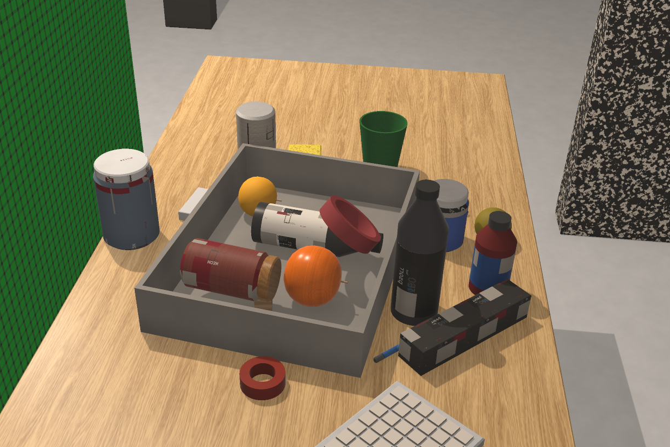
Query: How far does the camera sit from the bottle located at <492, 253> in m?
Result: 1.097 m.
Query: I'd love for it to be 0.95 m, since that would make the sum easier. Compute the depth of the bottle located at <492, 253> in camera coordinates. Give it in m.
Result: 1.097 m.
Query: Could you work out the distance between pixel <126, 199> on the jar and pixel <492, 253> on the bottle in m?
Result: 0.525 m.
